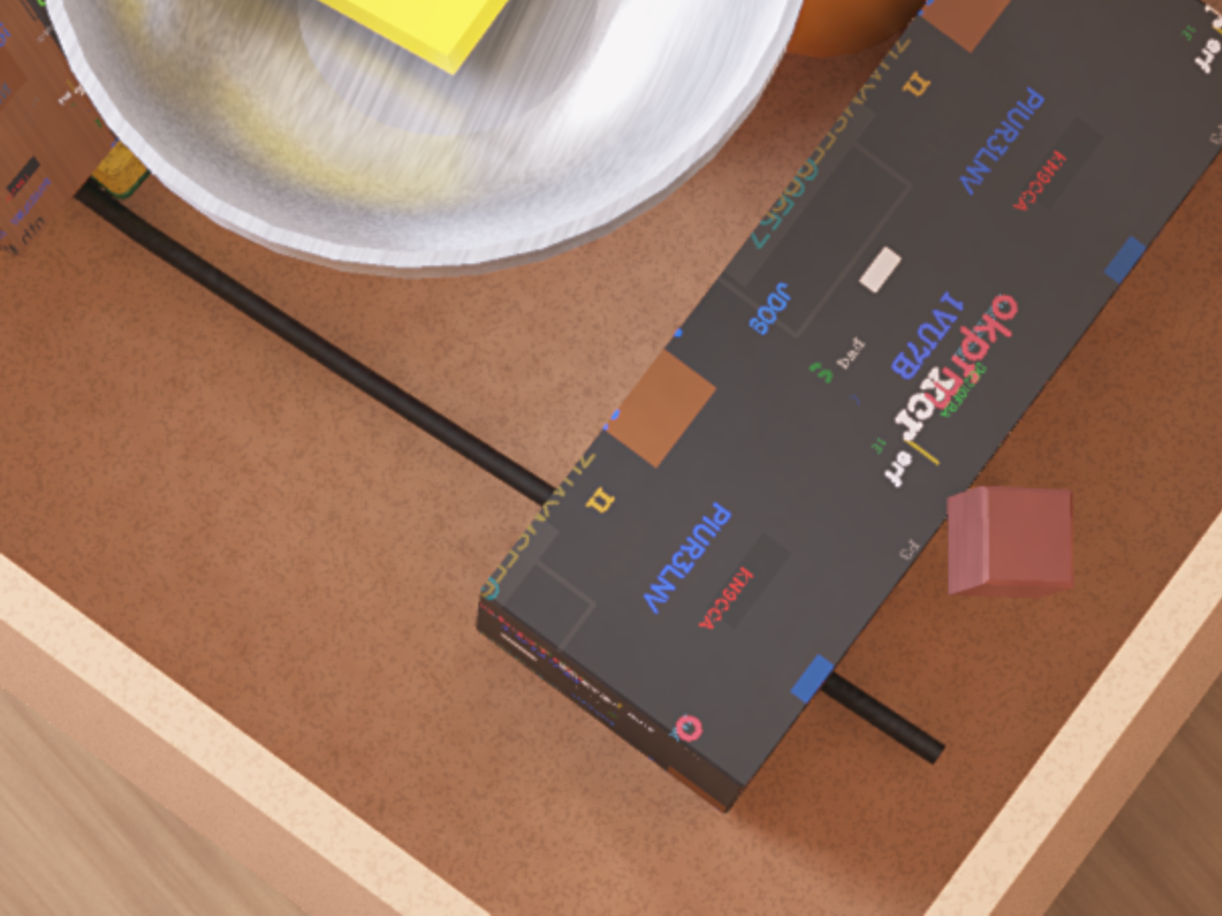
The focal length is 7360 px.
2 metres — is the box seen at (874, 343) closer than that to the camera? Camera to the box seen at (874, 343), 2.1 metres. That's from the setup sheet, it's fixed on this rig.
No

